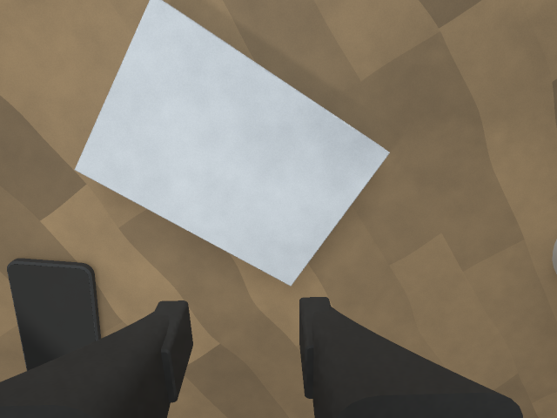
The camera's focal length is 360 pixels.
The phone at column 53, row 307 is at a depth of 12.7 inches.
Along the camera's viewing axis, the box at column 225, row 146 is 9.7 inches out.
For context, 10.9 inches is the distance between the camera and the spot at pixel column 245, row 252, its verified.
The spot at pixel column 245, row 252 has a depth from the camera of 10.9 inches.
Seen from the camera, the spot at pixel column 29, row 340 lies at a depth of 13.3 inches.
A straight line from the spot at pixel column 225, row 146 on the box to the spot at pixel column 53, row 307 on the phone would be 8.8 inches long.
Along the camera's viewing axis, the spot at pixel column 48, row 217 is 11.9 inches out.
